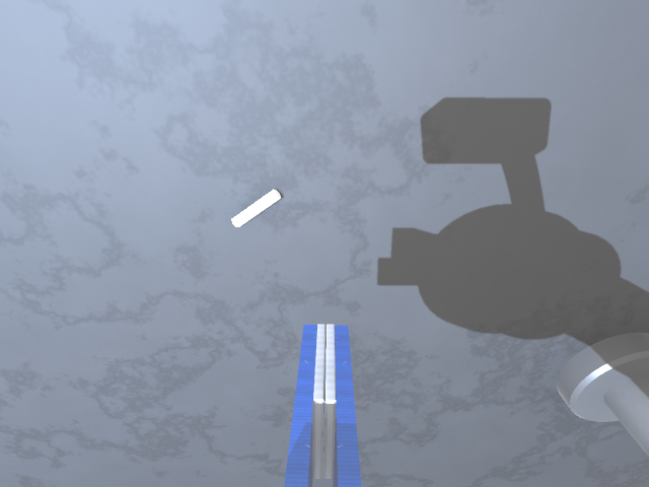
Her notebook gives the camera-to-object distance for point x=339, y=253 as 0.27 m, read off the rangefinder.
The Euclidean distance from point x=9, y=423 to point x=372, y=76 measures 0.49 m.
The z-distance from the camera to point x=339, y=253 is 0.27 m.
